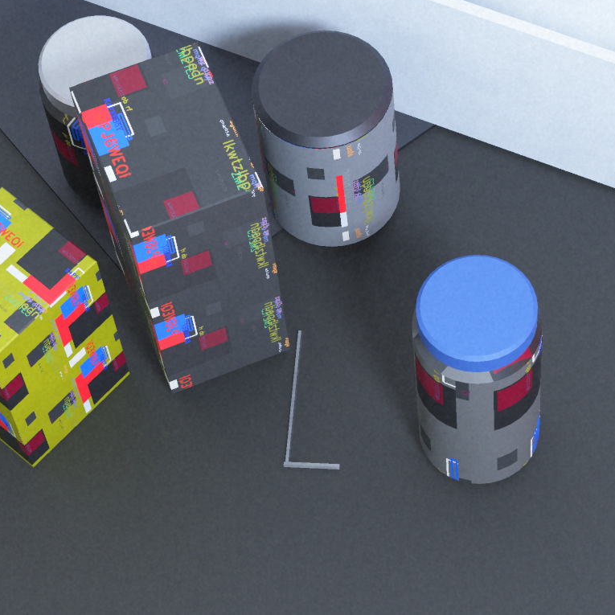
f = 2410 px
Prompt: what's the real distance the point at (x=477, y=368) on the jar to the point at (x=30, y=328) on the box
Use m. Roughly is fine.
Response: My estimate is 0.22m.

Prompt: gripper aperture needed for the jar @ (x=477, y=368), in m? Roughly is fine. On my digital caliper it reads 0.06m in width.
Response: 0.06m wide.

